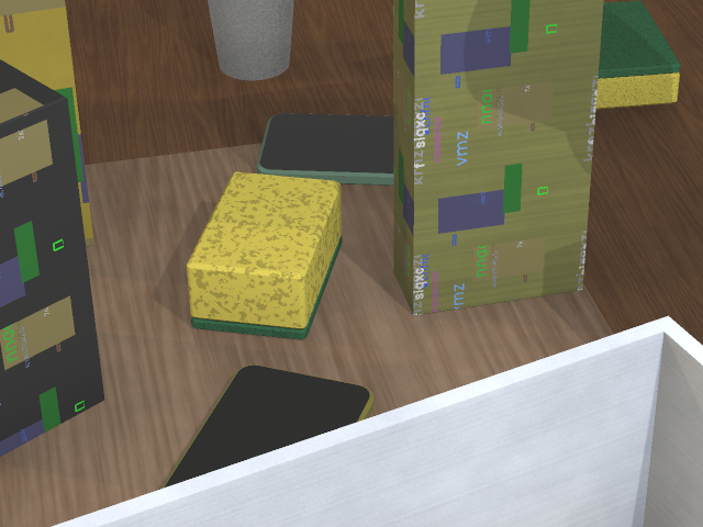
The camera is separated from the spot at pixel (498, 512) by 67.9 centimetres.
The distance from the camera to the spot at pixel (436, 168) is 84 centimetres.
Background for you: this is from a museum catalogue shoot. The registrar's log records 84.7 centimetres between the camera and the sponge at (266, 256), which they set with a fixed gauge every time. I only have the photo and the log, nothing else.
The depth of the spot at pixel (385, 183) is 97.4 centimetres.
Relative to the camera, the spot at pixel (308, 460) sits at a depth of 60.4 centimetres.
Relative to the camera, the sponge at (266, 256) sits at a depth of 84.7 centimetres.
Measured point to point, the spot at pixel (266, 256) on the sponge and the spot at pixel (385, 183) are 14.7 centimetres apart.
